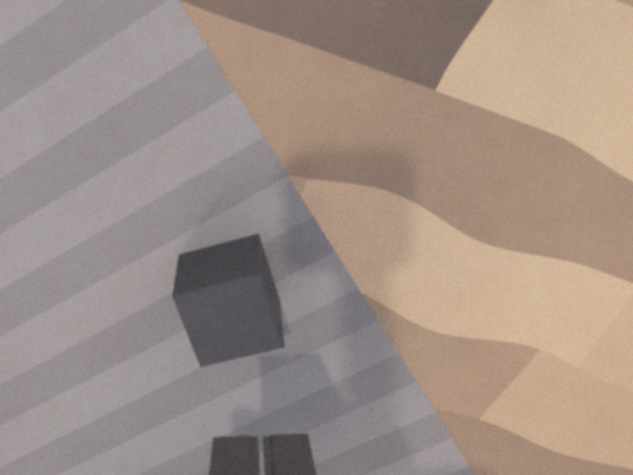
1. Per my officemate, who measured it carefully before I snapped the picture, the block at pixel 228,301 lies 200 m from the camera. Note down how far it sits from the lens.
200 m can't be right. It looks like about 196 millimetres.
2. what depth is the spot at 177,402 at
Its depth is about 244 millimetres.
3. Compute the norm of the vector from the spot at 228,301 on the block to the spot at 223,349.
About 17 millimetres, straight-line.
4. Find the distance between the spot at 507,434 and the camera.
About 264 millimetres.
